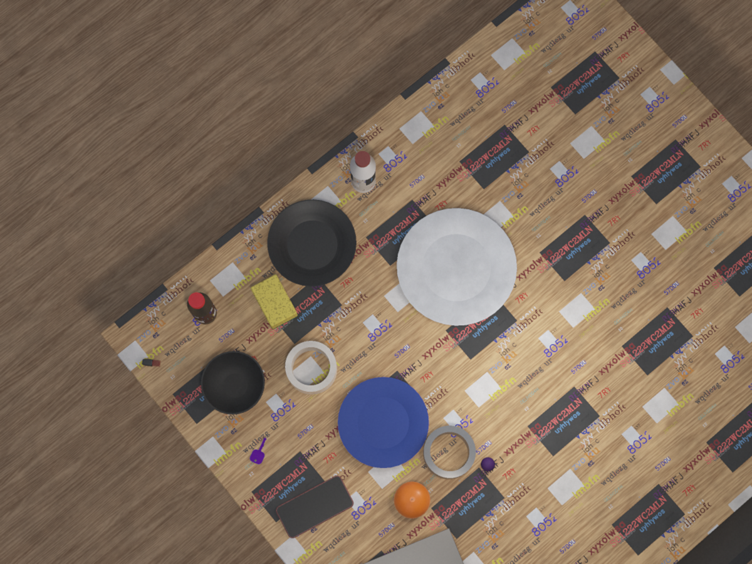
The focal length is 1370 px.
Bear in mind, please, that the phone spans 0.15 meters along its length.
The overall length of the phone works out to 0.15 meters.
